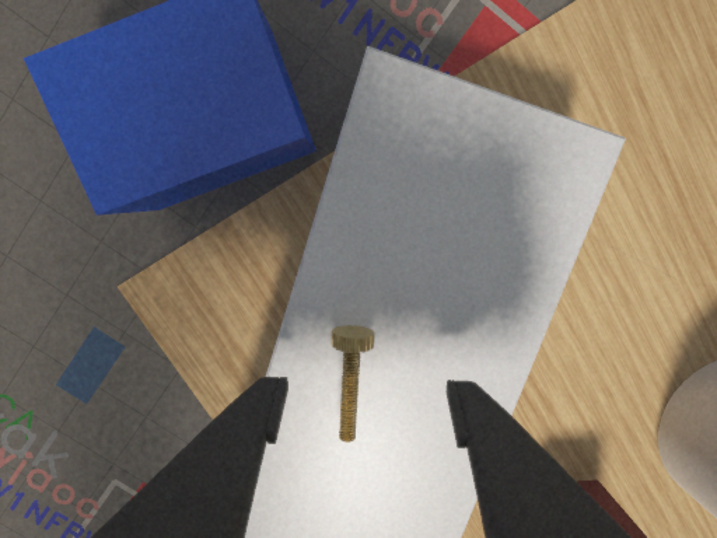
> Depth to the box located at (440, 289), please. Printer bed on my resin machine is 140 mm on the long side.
124 mm
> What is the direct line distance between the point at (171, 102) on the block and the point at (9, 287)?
104 mm
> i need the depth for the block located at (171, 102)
111 mm
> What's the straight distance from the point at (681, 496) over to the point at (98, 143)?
242 mm
